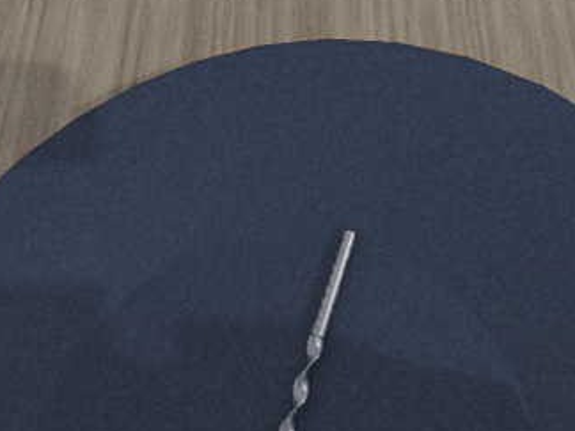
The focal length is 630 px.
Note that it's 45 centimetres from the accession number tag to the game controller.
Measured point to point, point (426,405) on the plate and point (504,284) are 2.8 centimetres apart.
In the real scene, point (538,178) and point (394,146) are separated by 3.2 centimetres, point to point.
